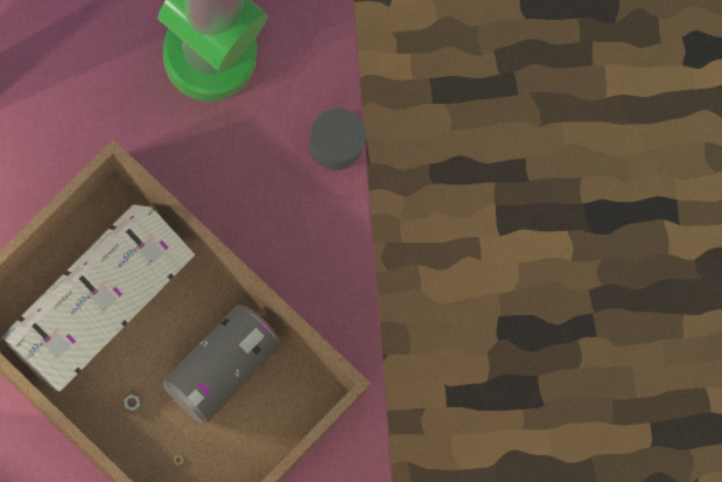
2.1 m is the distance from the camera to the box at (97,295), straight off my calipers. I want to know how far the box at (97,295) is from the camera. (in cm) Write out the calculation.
Distance = 210.0 cm (given)
There's nothing to calculate: the depth is 210.0 cm.
